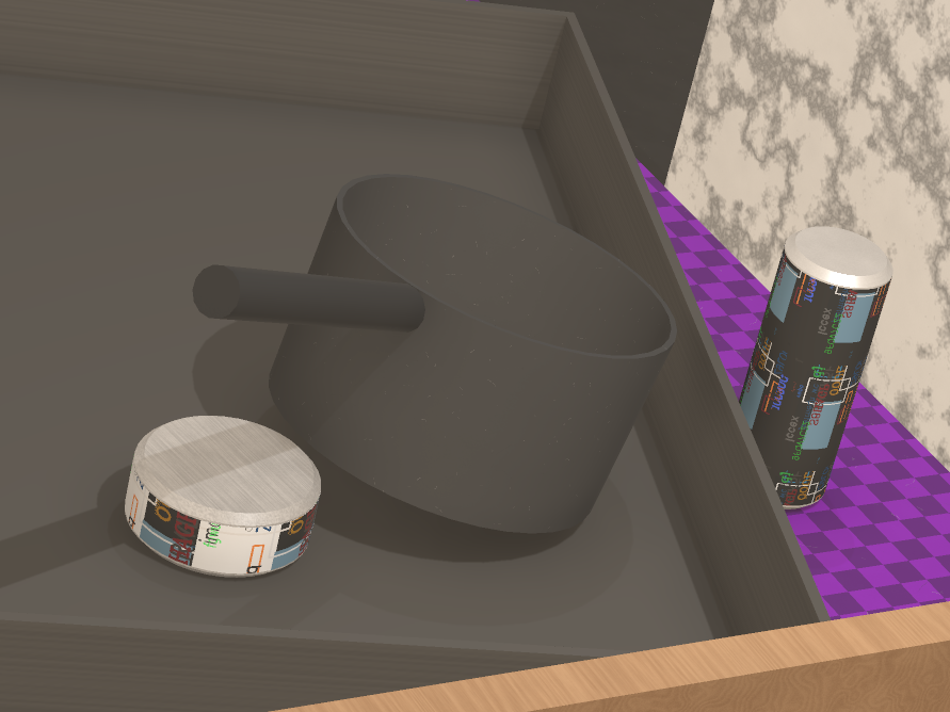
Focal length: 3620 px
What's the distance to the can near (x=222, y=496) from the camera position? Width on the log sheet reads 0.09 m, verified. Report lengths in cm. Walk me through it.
Physical size ~ 9.0 cm (given)
Endpoints: (129, 477), (314, 514)
Size in the image = sqrt((314 - 129)**2 + (514 - 477)**2) = 189 px
Depth = focal length * physical size / size in the image = 3620 * 9.0 / 189 = 172.4 cm
